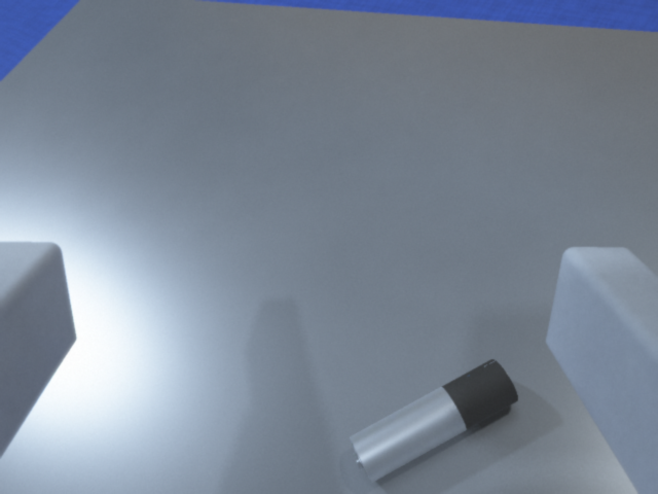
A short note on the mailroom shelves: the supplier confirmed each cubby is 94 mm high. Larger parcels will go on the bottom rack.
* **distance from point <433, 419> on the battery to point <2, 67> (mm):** 343
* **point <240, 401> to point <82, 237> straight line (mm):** 117
